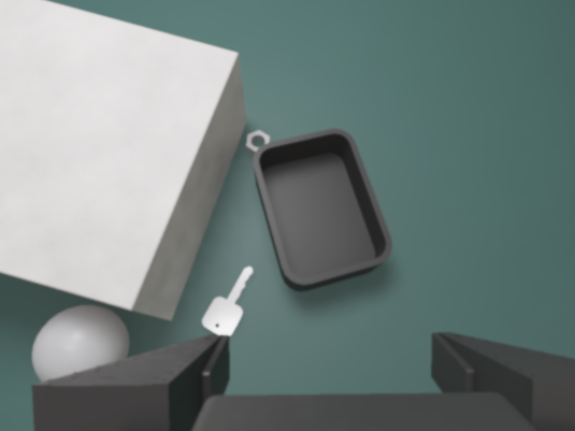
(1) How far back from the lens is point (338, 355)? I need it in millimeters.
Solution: ~297 millimetres
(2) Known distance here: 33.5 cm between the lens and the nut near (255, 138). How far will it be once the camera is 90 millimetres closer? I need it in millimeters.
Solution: 245 millimetres
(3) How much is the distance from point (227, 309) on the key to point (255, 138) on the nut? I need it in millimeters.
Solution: ~145 millimetres
